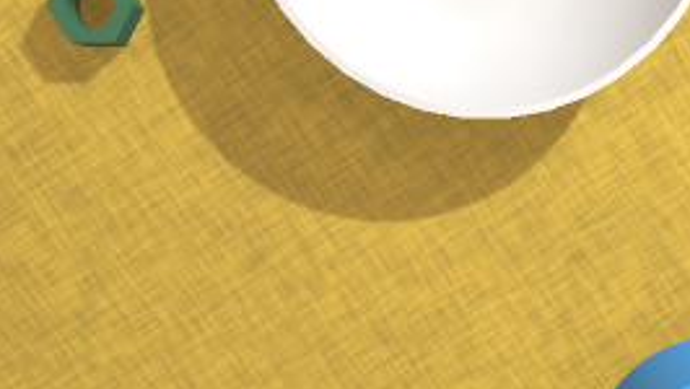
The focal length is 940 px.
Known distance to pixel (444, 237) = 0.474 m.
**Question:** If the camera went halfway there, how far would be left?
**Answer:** 0.237 m

